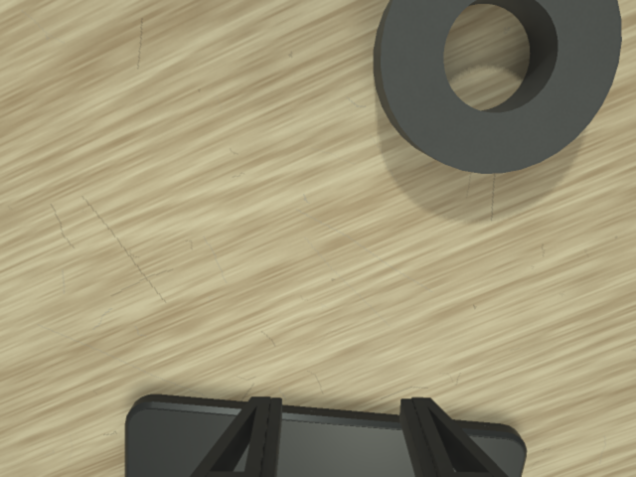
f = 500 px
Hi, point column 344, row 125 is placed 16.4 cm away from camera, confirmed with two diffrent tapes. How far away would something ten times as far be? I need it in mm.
1640
